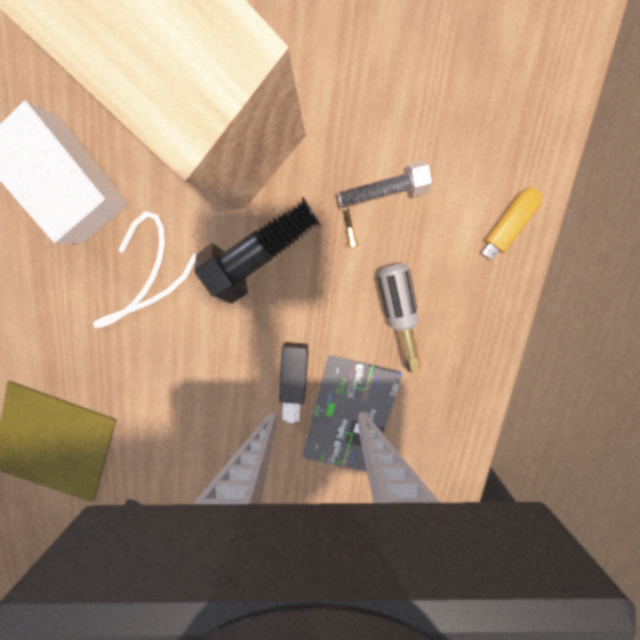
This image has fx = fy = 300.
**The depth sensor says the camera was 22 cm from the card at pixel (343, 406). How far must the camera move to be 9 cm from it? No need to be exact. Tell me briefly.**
That comes to 13 cm.

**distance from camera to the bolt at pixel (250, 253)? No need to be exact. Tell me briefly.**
17 cm.

